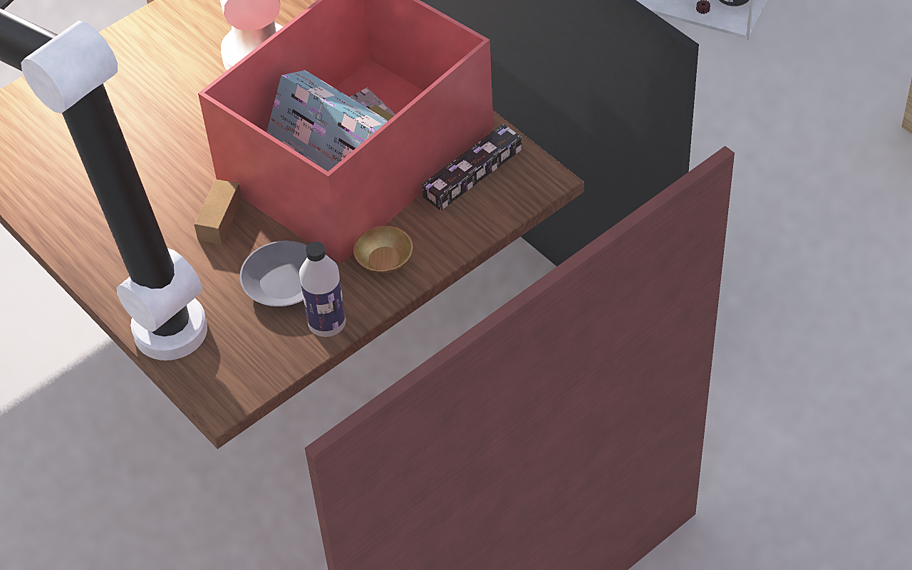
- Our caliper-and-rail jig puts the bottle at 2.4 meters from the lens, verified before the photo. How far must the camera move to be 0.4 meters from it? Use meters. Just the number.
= 2
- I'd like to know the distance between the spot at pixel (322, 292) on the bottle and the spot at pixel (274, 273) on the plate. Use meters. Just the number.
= 0.16
